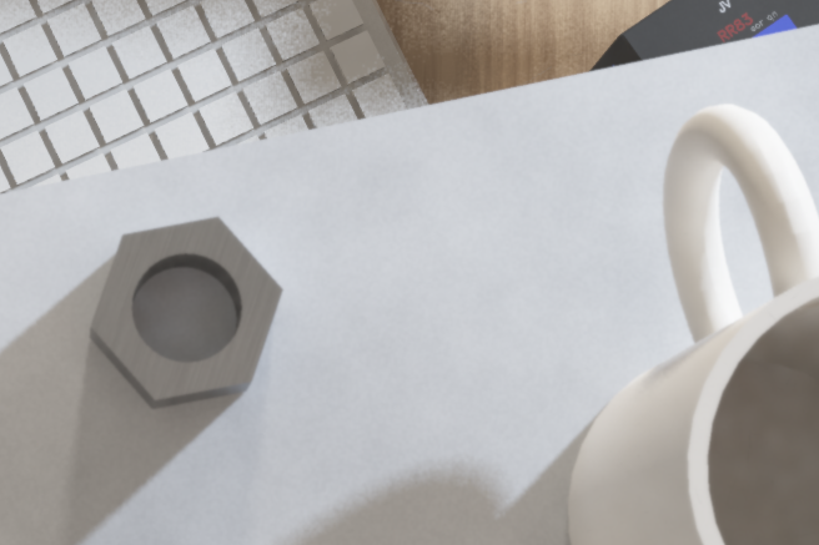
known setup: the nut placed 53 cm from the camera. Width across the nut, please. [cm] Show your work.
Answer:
Distance from the camera ~ 53.0 cm, as given
Opposite edges: (105, 285), (265, 340)
Size in the image = sqrt((265 - 105)**2 + (340 - 285)**2) = 169 px
Focal length ~ 2790 px
True size = distance from the camera * size in the image / focal length = 53.0 * 169 / 2790 = 3.2 cm
